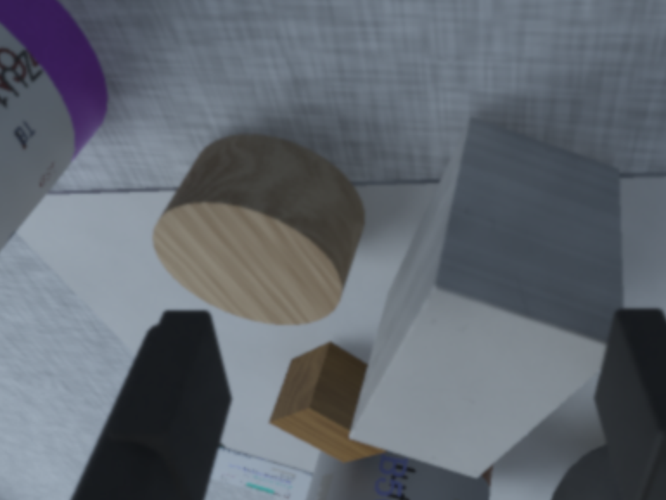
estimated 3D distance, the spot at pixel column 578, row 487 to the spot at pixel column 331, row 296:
0.109 metres
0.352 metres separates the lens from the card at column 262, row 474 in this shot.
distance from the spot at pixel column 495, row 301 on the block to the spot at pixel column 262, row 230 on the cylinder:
0.059 metres
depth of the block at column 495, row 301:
0.106 metres
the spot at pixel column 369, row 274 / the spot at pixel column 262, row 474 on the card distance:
0.203 metres
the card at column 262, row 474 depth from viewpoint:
0.352 metres
